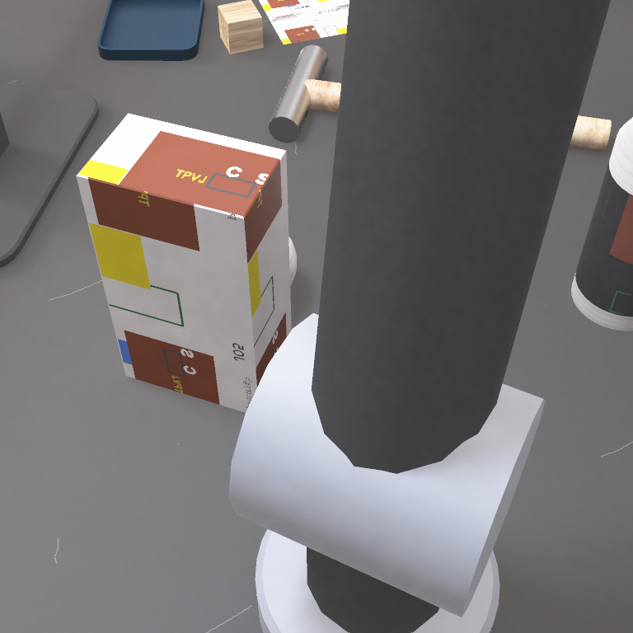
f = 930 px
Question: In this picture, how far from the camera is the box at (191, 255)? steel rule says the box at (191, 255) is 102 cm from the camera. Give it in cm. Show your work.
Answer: Distance ≈ 102.0 cm (your figure)
No estimate is needed, so the answer is 102.0 cm.
